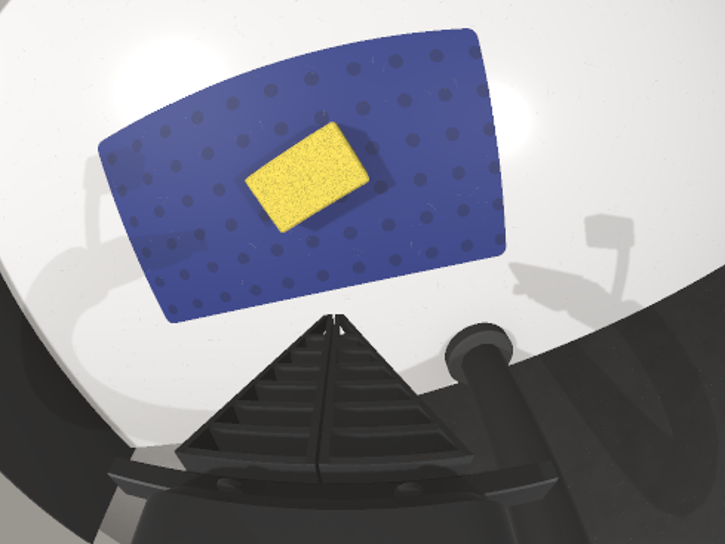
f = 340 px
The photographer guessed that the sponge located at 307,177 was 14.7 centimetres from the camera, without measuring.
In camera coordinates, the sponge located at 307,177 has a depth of 28.4 centimetres.
